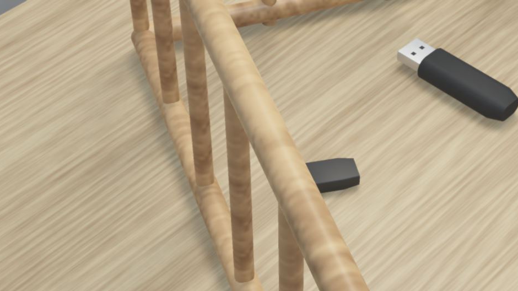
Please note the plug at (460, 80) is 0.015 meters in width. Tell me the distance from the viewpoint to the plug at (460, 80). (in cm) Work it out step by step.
True size = 1.5 cm, as given
Endpoints: (448, 94), (467, 63)
Size in pixels = √((467 − 448)² + (94 − 63)²) = 36 px
Focal length ≈ 1070 px
Depth = focal length × true size / size in pixels = 1070 × 1.5 / 36 = 44.6 cm
